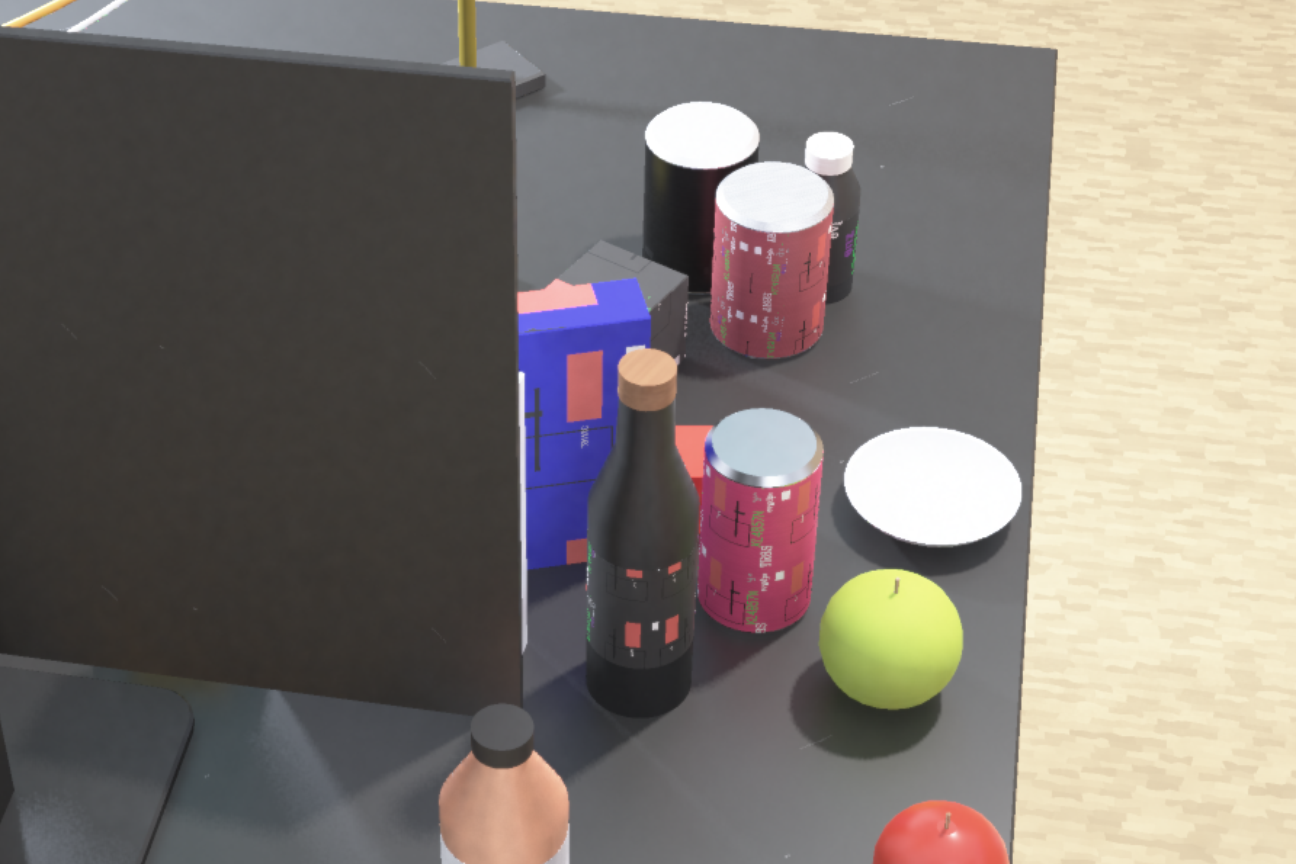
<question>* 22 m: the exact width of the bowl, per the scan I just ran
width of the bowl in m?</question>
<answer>About 0.1 m, going by the photo. Is 22 m a typo?</answer>
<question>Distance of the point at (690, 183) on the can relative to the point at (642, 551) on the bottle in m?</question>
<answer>0.39 m</answer>
